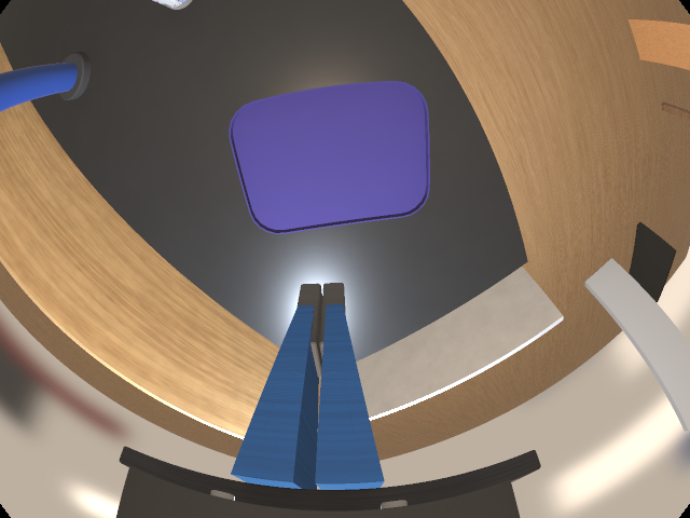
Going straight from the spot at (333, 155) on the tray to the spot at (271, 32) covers 20 cm.
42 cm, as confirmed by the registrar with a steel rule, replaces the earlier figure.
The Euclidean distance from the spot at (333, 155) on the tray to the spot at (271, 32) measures 42 cm.
